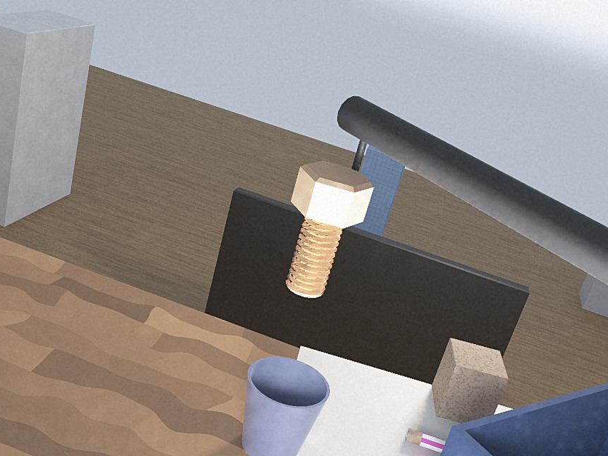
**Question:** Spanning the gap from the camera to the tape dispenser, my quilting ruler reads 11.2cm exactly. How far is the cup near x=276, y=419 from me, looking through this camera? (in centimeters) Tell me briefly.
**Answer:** That's 70.3cm.

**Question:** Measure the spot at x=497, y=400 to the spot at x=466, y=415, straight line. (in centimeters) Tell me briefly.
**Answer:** Close to 4.1cm.

